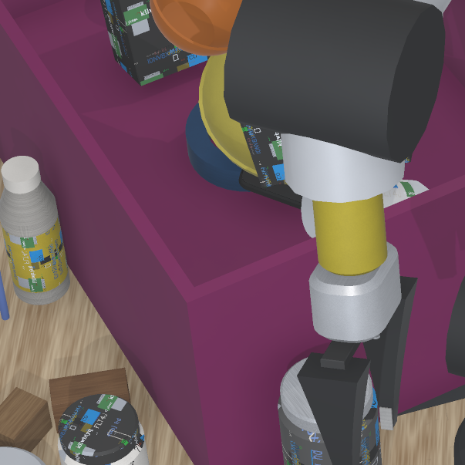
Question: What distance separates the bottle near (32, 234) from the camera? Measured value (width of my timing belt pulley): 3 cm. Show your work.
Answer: Real size ~ 4.6 cm
Endpoints: (3, 235), (59, 224)
Size in pixels = sqrt((59 - 3)**2 + (235 - 224)**2) = 57 px
Focal length ~ 2770 px
Depth = focal length * real size / size in pixels = 2770 * 4.6 / 57 = 223.5 cm
